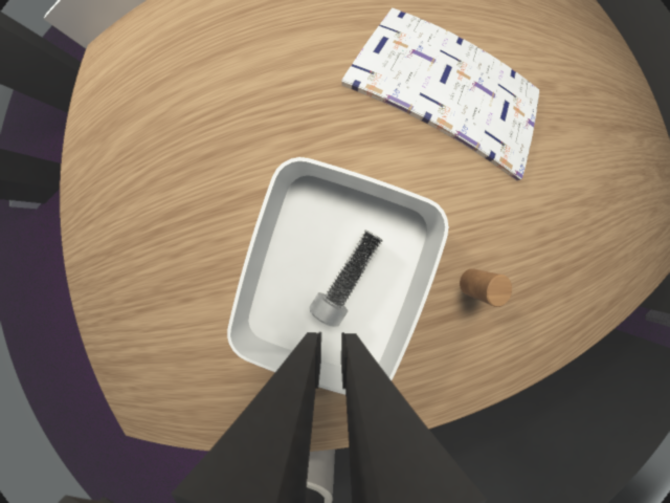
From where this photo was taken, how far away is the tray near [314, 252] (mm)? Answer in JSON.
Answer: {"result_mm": 234}
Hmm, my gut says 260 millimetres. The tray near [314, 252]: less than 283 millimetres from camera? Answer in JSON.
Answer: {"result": true}
